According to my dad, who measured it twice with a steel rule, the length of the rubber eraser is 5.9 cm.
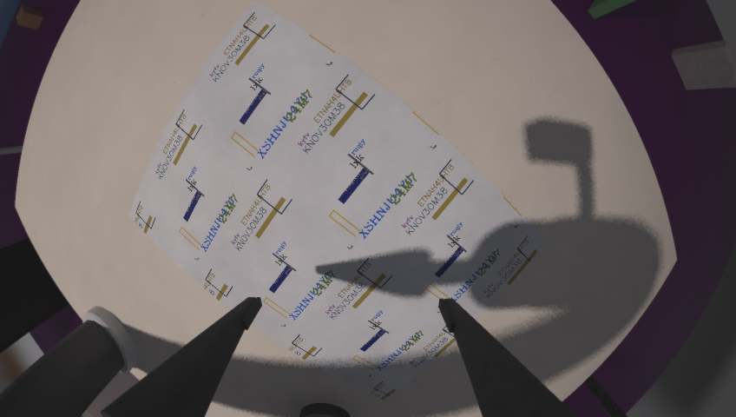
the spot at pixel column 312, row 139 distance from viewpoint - 18 cm
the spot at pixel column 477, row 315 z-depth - 21 cm
